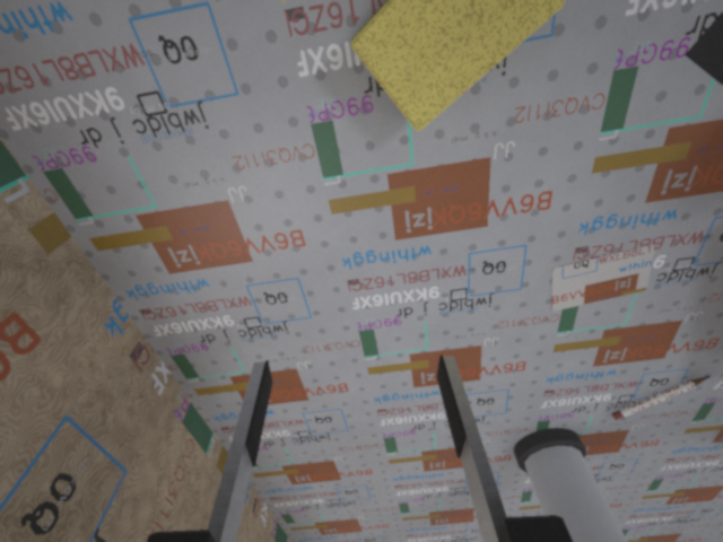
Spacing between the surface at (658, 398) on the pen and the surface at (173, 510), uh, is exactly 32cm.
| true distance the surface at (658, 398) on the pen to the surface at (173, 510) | 32cm |
